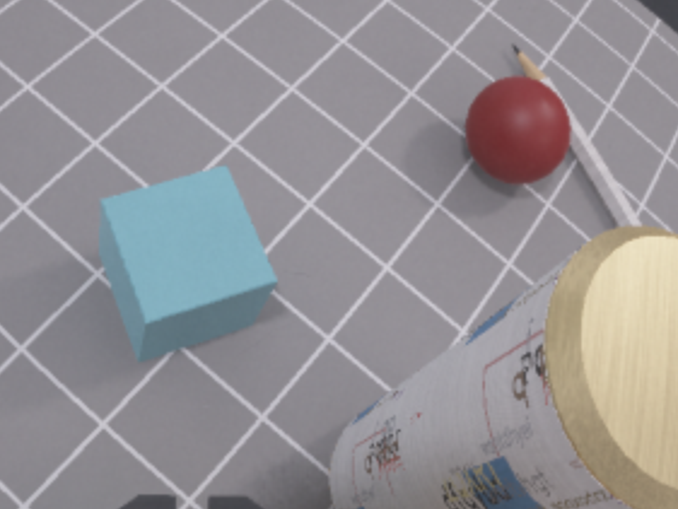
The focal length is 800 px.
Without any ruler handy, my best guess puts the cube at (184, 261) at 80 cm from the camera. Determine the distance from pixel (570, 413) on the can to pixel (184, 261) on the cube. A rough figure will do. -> 12 cm.
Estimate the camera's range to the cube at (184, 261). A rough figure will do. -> 21 cm.
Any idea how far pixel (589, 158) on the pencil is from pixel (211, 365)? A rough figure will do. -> 17 cm.
